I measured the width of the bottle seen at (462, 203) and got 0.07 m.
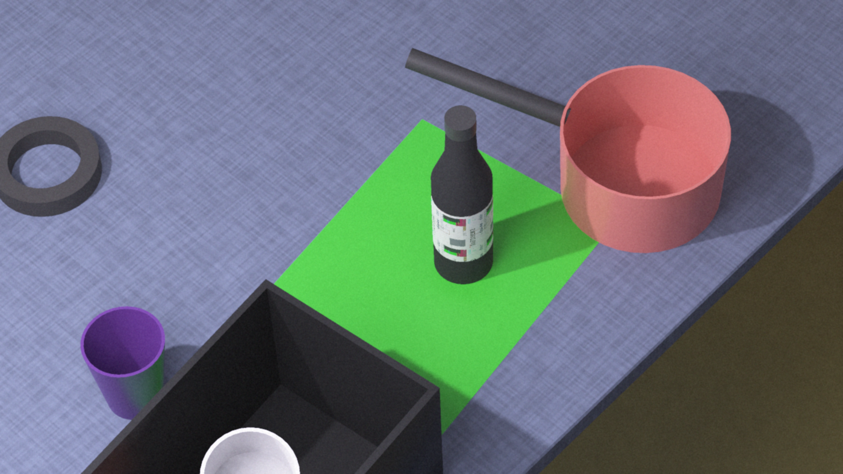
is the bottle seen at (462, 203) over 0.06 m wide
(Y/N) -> Y.
